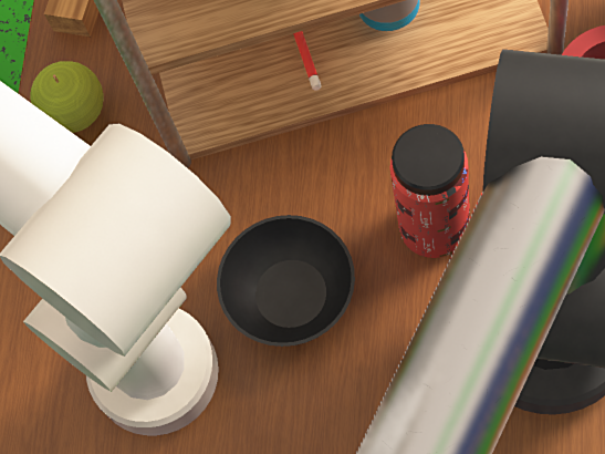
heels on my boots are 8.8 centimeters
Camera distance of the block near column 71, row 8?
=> 129.7 centimeters
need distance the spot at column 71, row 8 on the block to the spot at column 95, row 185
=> 64.3 centimeters
